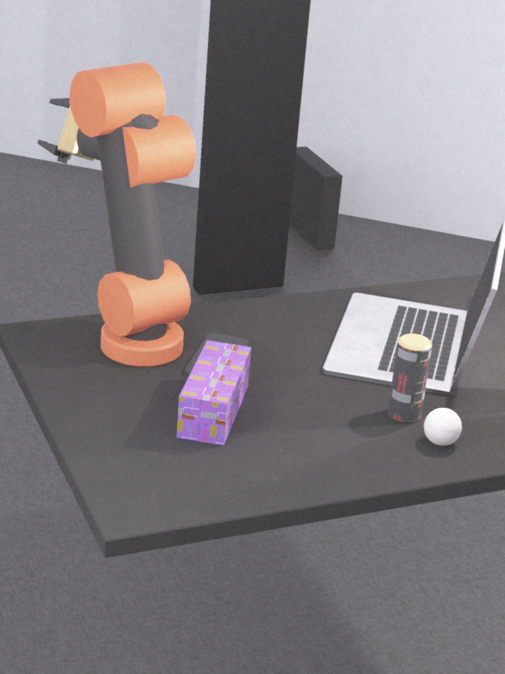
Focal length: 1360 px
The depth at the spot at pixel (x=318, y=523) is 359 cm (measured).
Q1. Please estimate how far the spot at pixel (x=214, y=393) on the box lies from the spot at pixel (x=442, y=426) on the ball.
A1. 40 cm

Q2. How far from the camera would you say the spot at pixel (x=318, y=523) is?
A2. 359 cm

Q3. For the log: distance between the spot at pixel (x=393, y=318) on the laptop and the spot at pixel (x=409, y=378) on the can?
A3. 41 cm

